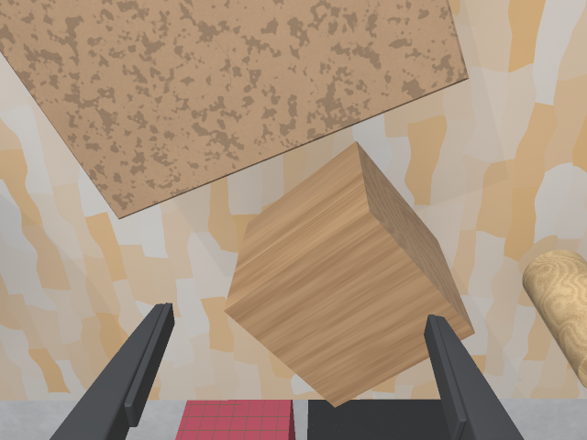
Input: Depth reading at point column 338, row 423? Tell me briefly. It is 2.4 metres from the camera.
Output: In camera coordinates, point column 338, row 423 has a depth of 2.4 metres.
